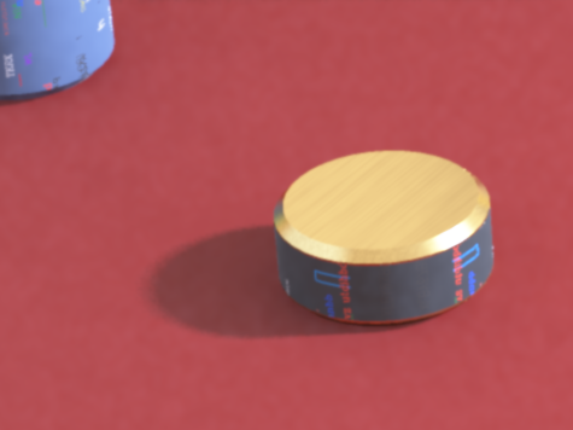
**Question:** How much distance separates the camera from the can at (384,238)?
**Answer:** Its depth is about 5.6 ft.

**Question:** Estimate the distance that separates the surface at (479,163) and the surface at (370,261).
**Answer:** My estimate is 0.5 ft.

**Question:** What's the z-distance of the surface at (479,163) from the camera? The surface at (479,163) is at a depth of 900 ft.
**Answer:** 900 ft can't be right. It looks like about 5.9 ft.

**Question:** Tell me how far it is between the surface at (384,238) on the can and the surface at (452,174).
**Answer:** I'd say 0.2 ft.

